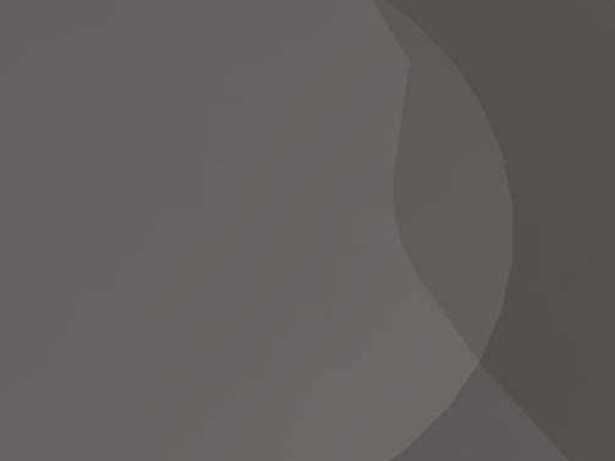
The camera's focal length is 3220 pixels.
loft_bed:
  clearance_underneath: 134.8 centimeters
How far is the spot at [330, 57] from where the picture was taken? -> 66.8 centimeters
